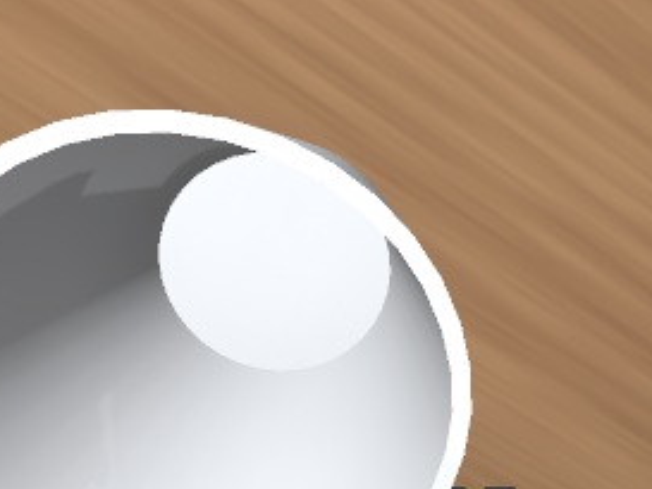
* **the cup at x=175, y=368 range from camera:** 186 mm
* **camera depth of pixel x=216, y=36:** 184 mm
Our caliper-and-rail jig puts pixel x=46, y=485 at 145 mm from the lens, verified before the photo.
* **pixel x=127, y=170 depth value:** 151 mm
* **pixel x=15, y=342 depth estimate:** 149 mm
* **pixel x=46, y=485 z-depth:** 145 mm
